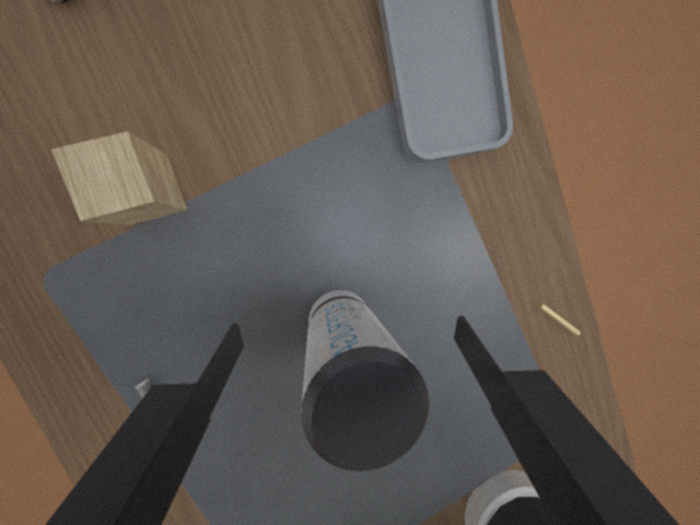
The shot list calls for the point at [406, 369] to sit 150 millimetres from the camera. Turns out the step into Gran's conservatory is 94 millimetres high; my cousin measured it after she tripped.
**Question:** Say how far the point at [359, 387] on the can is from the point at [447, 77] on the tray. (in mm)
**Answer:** 258 millimetres

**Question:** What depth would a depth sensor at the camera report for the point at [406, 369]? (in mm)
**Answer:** 105 millimetres

